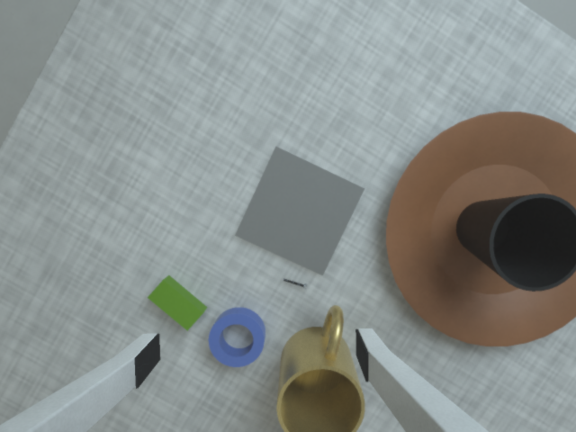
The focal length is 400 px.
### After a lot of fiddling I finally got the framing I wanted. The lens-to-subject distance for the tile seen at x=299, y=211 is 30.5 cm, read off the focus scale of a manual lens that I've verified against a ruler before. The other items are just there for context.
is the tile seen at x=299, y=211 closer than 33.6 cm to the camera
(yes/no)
yes

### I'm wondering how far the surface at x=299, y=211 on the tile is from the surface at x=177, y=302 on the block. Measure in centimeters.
11.4 cm

